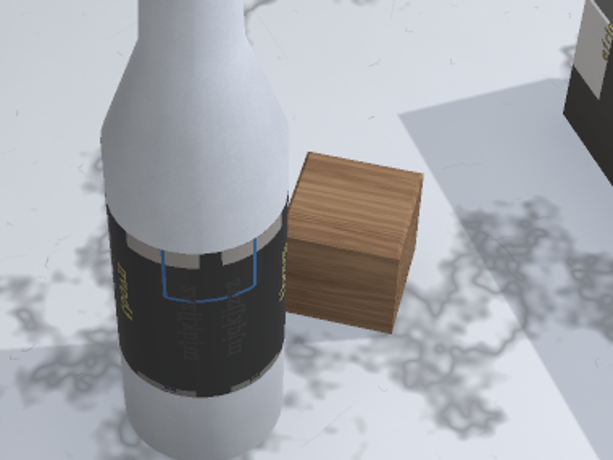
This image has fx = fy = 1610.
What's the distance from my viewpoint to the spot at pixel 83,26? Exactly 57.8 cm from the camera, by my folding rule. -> 57.8 cm
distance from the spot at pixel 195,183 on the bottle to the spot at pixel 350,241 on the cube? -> 9.9 cm
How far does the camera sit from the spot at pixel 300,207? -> 47 cm
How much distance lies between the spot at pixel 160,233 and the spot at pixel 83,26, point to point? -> 21.3 cm
